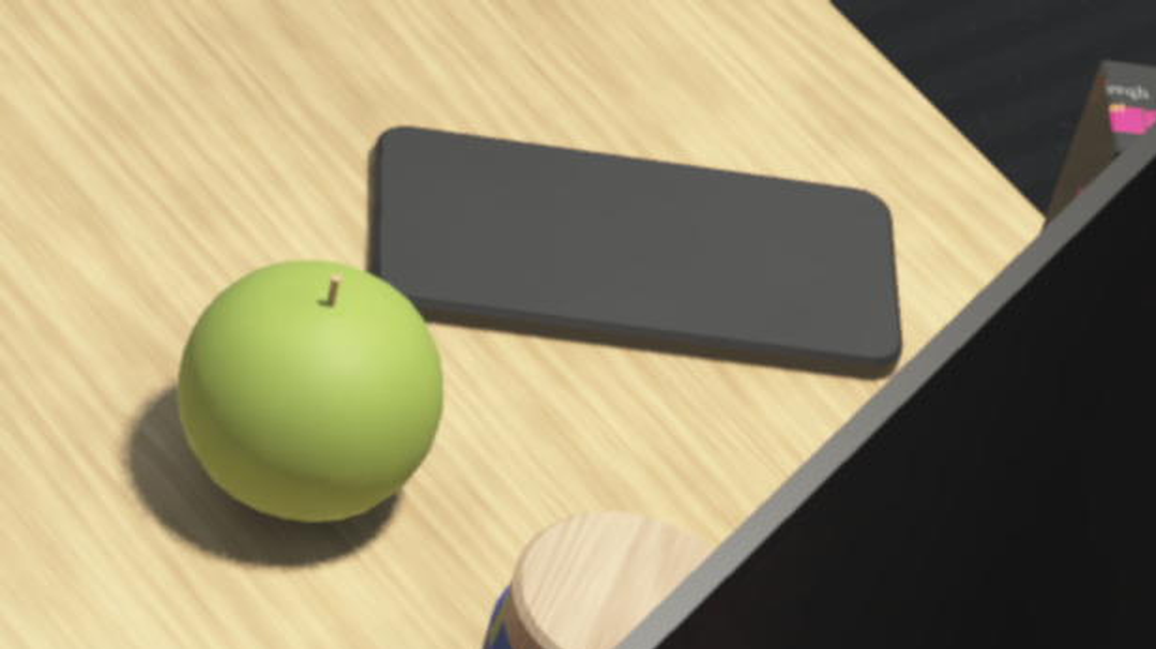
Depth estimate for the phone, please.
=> 1.47 m.
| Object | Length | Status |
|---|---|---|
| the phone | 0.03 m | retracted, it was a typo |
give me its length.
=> 0.16 m.
